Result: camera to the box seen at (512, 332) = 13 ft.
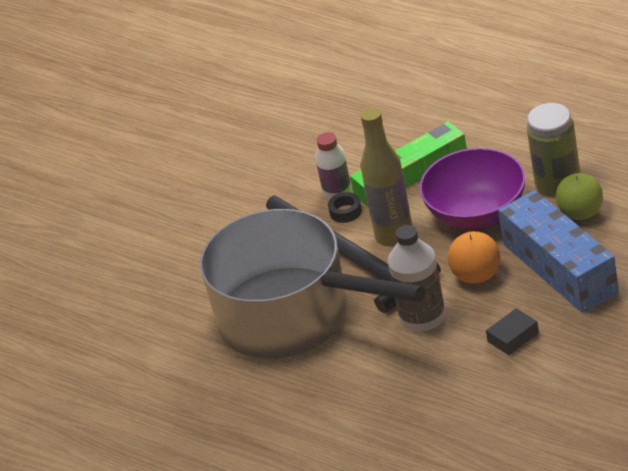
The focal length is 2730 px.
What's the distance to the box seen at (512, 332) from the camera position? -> The depth is 13 ft.
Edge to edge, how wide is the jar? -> 0.2 ft
